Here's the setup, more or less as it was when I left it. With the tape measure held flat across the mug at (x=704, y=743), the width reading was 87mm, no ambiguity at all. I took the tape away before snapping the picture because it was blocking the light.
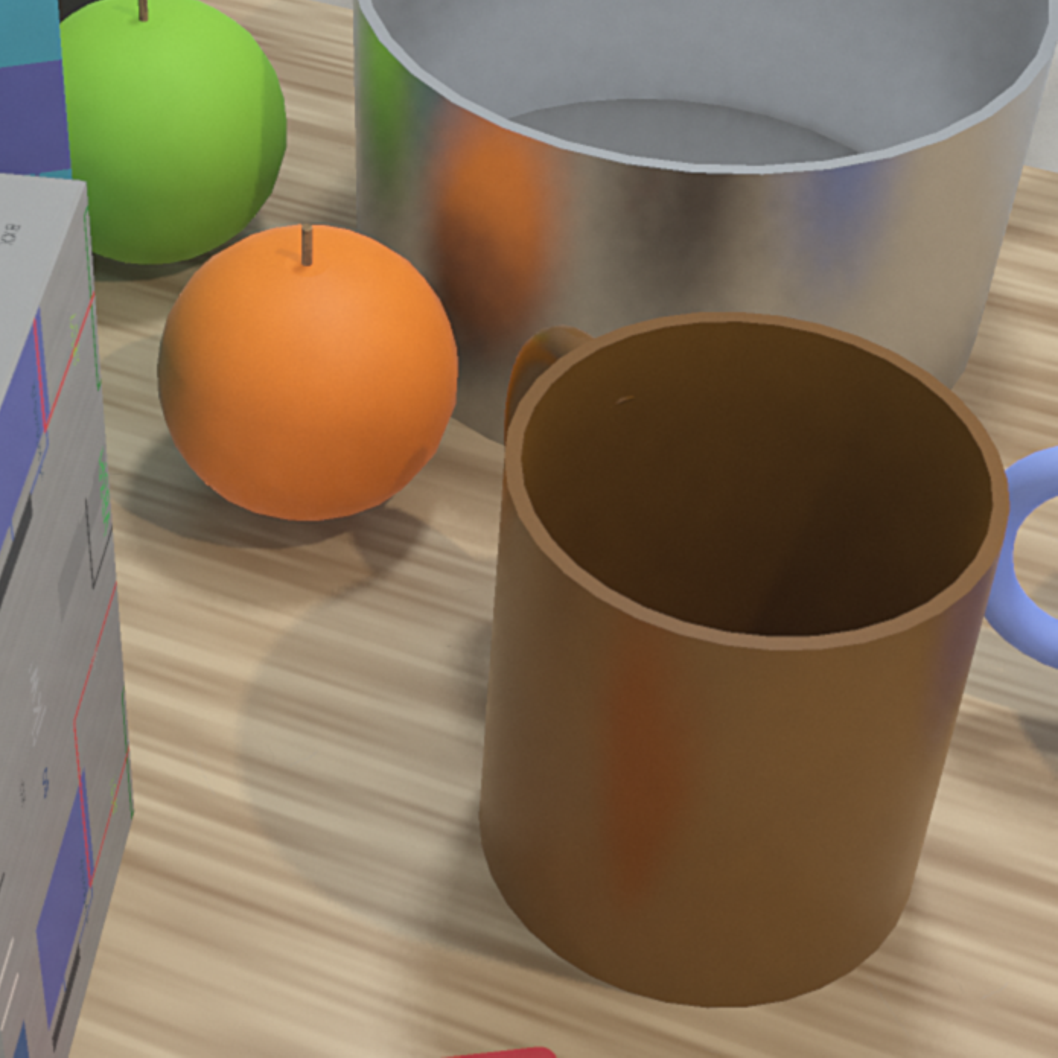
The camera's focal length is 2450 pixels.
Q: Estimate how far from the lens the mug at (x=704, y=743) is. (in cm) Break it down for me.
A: Physical span ≈ 8.7 cm, as given
Edge pixels: (492, 645), (966, 675)
Apparent span = √((966 - 492)² + (675 - 645)²) = 475 px
Distance = focal length · physical span / apparent span = 2450 · 8.7 / 475 = 44.9 cm
